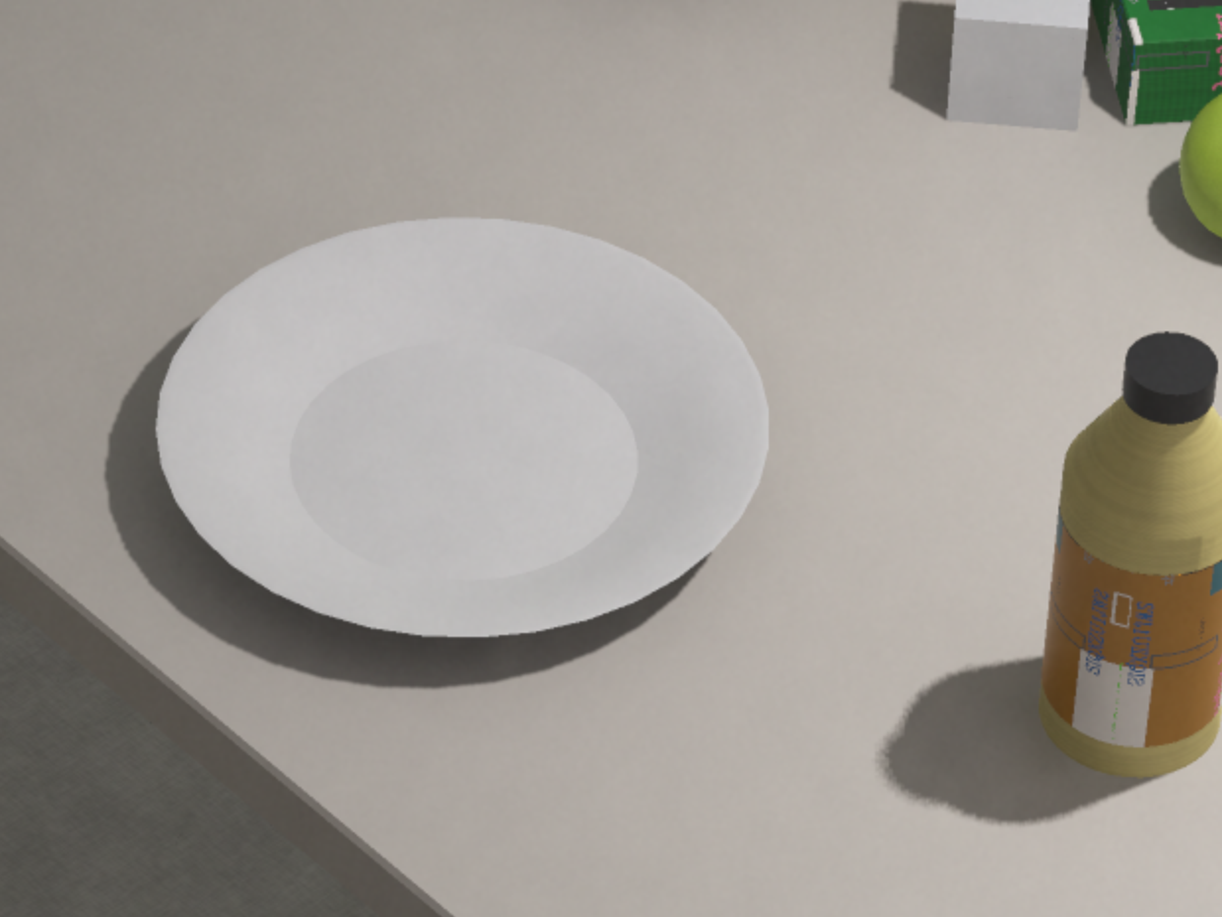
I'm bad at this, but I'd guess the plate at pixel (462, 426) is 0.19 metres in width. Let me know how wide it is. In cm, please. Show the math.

Distance ≈ 197.9 cm
Edge pixels: (156, 426), (767, 426)
Apparent size = 767 − 156 = 611 px
Focal length ≈ 5630 px
Real size = distance × apparent size ÷ focal length = 197.9 × 611 ÷ 5630 = 21.5 cm
